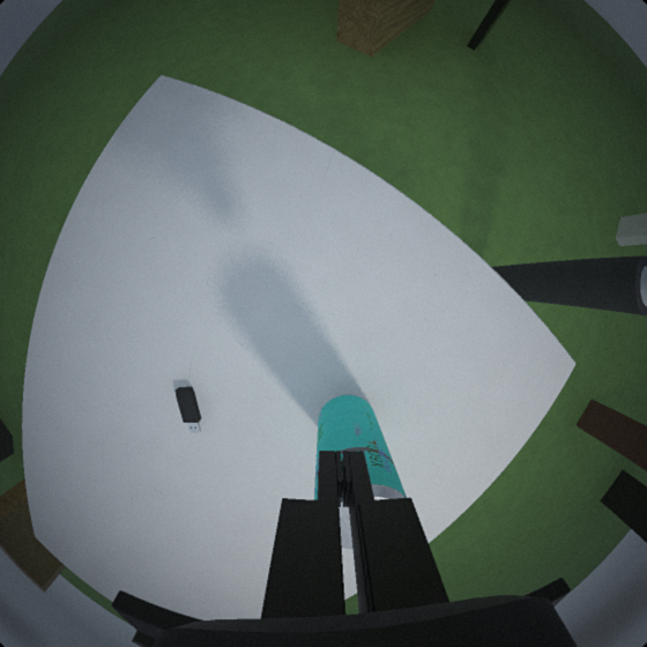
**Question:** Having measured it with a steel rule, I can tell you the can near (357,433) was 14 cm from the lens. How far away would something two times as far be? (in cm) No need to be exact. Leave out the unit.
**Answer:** 28

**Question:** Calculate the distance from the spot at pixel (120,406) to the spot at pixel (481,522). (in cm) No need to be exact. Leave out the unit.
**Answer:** 128

